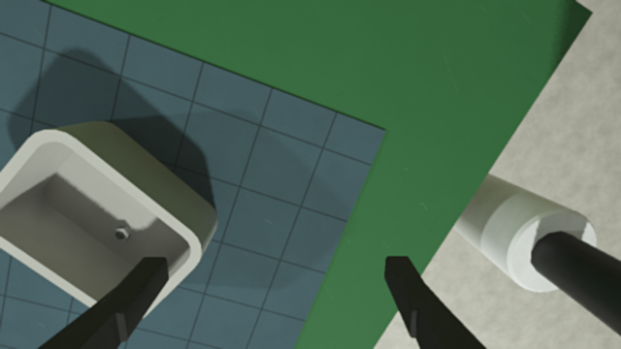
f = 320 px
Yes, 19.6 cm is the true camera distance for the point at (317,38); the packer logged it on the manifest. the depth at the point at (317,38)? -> 19.6 cm.
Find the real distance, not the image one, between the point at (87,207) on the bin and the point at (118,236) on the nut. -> 2.7 cm.
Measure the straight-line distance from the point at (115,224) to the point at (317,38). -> 18 cm.
